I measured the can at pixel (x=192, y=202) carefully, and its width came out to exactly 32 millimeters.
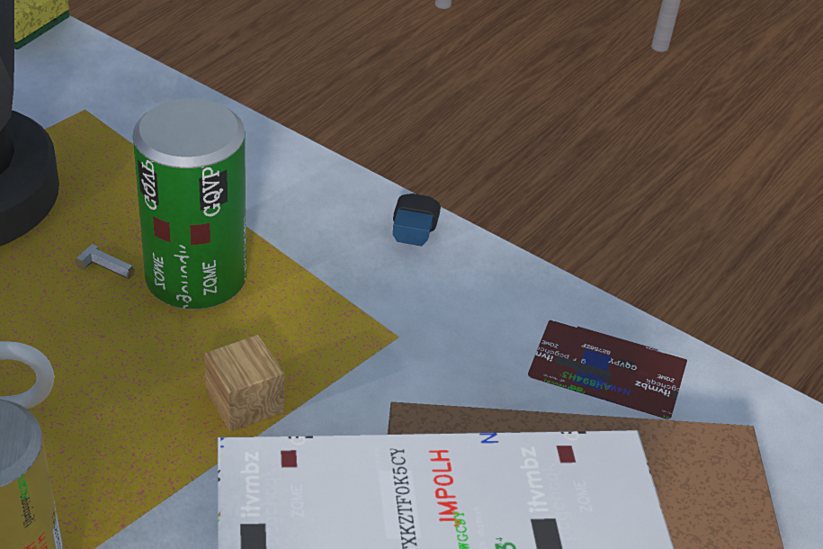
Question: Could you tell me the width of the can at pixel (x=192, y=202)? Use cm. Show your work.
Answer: True size ~ 3.2 cm, as given
No estimate is needed, so the answer is 3.2 cm.
